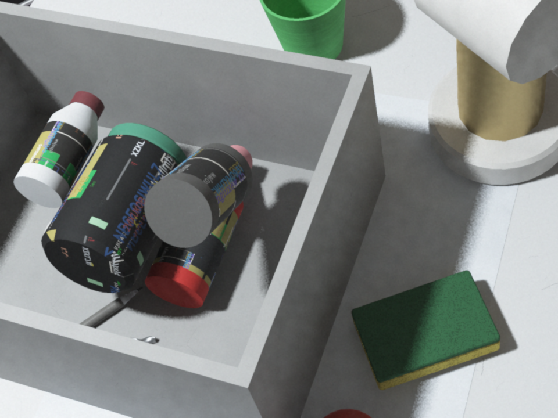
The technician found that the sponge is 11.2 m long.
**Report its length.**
11.2 m can't be right. It looks like about 11.2 cm.

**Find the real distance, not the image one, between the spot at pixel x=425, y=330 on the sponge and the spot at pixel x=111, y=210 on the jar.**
About 28.9 cm apart.

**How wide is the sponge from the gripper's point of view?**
About 7.6 cm.

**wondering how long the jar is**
Probably 15.4 cm.

